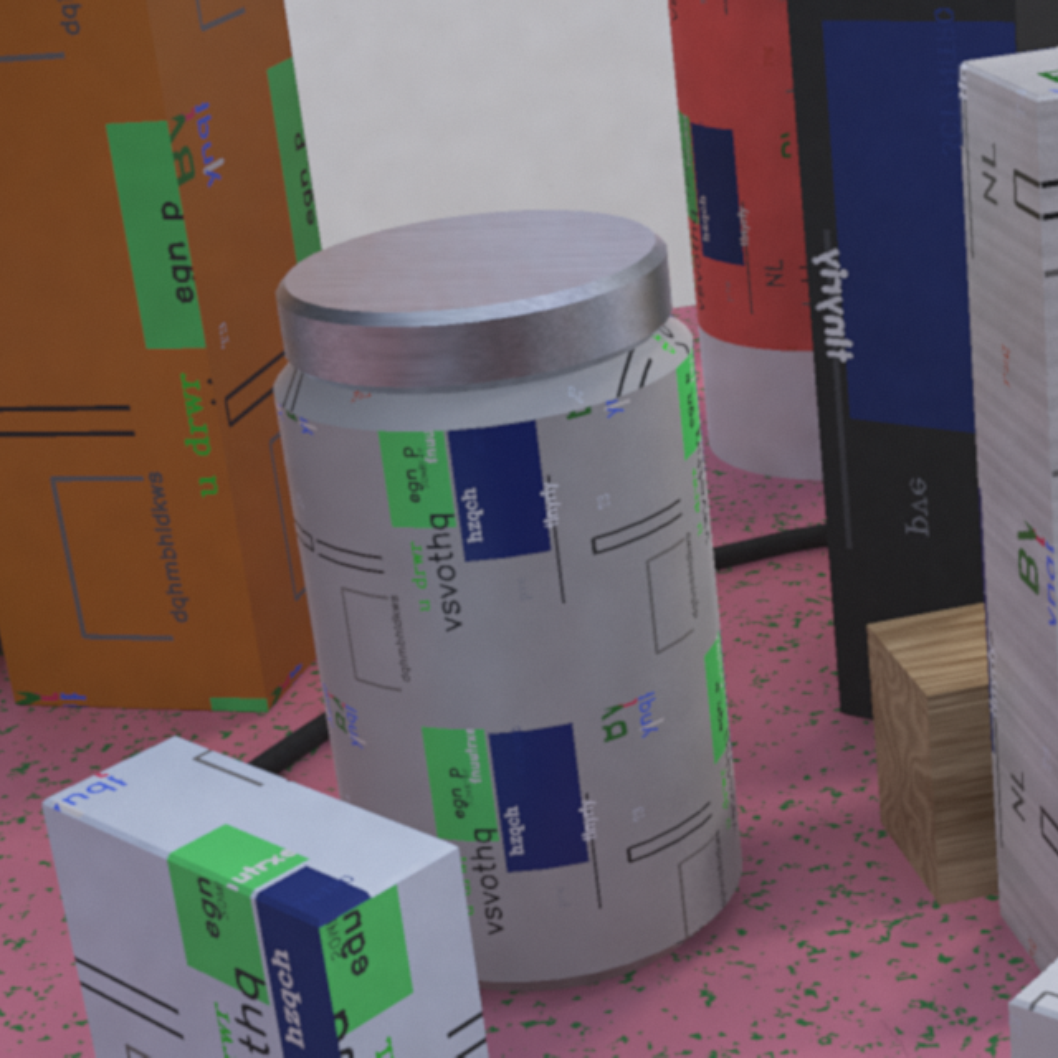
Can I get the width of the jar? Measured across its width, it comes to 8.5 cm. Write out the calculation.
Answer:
True span ≈ 8.5 cm (as stated)
No estimate is needed, so the answer is 8.5 cm.
